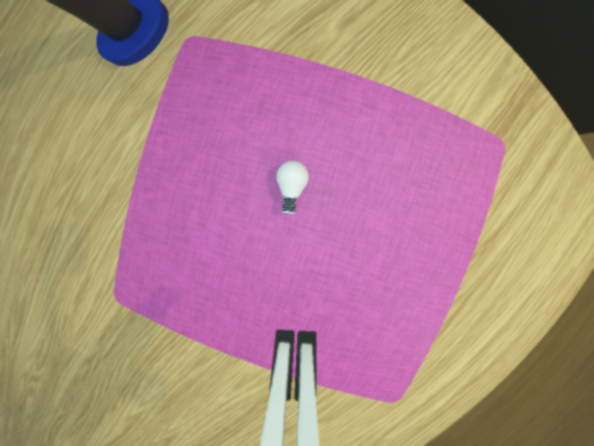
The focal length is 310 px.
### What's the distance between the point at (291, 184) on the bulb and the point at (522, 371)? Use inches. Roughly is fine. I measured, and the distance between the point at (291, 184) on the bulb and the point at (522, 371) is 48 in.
48 in

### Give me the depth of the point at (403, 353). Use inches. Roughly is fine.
about 9 in

